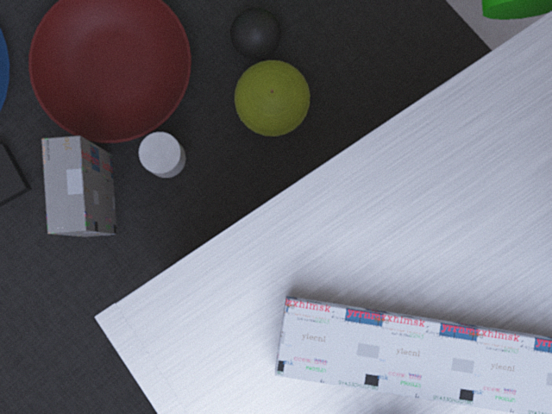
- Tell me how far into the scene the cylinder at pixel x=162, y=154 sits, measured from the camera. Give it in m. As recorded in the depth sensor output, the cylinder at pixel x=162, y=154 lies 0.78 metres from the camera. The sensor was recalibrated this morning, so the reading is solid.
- 0.78 metres
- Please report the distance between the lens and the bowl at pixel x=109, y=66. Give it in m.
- ~0.83 metres
